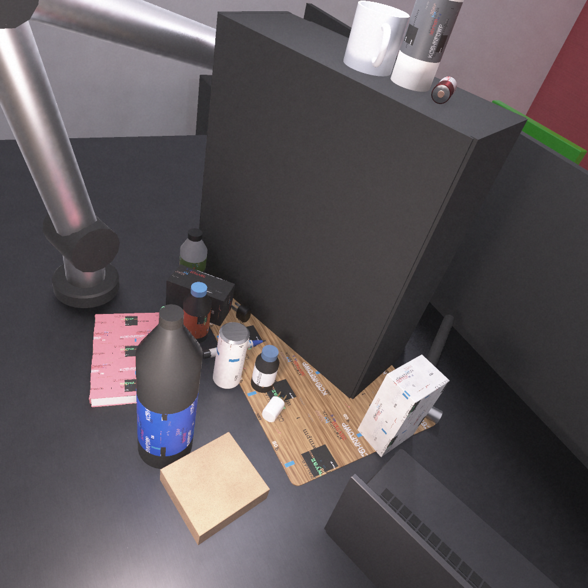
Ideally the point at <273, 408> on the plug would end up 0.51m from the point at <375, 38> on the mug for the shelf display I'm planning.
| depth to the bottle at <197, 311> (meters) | 0.902 |
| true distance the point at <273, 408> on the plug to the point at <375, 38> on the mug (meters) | 0.611 |
